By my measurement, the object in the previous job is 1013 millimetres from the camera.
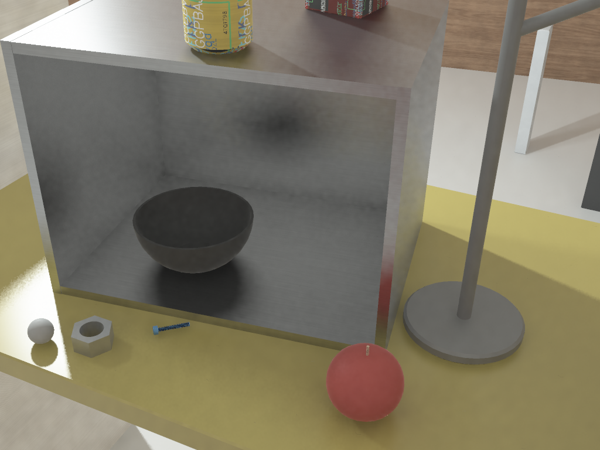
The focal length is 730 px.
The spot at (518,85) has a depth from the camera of 3617 millimetres.
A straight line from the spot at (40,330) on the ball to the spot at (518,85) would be 3270 millimetres long.
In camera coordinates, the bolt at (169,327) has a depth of 782 millimetres.
